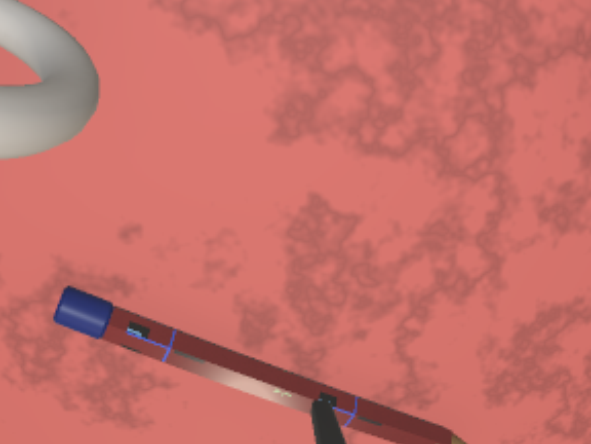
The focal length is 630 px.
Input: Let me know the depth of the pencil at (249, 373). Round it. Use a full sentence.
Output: The z-distance from the camera to the pencil at (249, 373) is 17 centimetres.
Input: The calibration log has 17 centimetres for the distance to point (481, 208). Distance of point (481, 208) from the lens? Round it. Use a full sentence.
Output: The distance between the lens and point (481, 208) is 17 centimetres.
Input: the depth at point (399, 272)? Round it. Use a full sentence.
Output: The depth of point (399, 272) is 18 centimetres.
